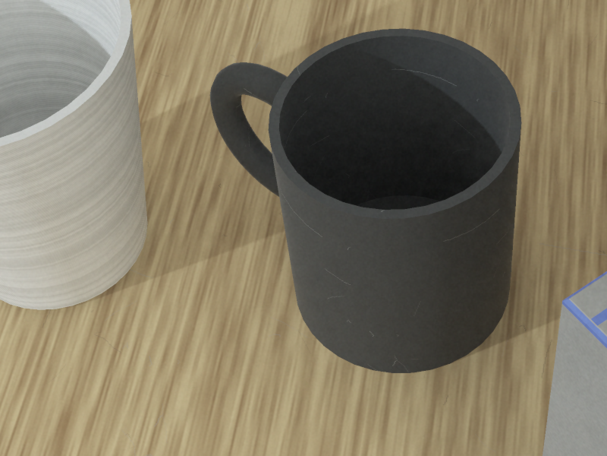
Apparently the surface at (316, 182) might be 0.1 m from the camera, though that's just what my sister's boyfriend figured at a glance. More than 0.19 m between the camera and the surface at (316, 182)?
yes
